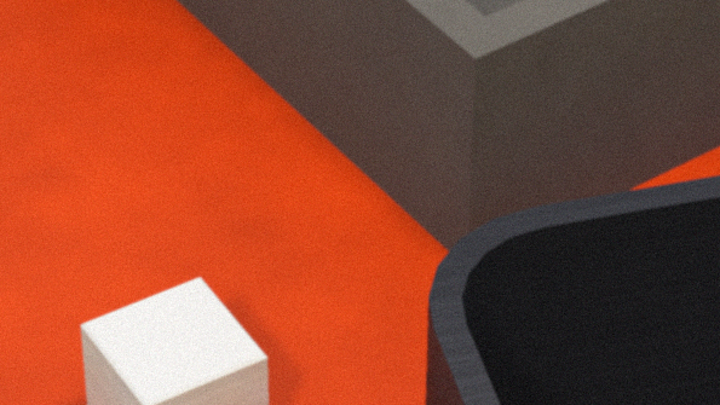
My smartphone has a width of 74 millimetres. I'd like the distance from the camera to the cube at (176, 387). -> I'd say 734 millimetres.
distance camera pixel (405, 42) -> Its depth is about 799 millimetres.
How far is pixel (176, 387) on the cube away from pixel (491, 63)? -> About 124 millimetres.
